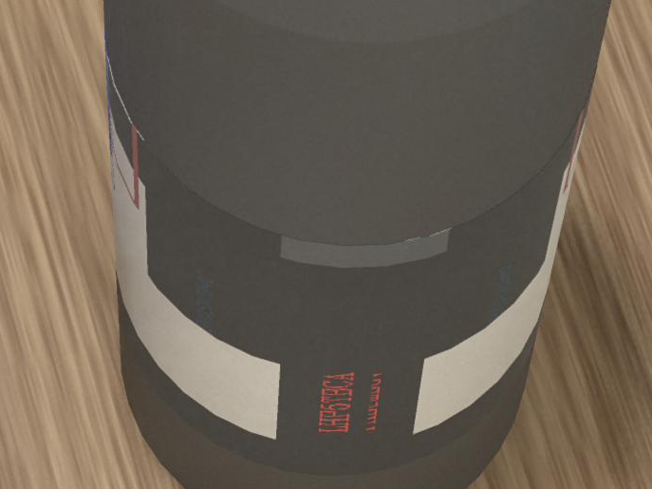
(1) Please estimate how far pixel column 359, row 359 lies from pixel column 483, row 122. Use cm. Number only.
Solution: 9.4
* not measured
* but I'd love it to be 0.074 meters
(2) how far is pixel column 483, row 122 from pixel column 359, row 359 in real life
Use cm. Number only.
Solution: 9.4
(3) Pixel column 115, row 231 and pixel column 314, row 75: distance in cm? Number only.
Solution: 14.9
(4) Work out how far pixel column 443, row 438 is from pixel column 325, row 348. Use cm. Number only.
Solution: 6.7
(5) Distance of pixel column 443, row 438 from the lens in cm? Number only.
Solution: 74.3
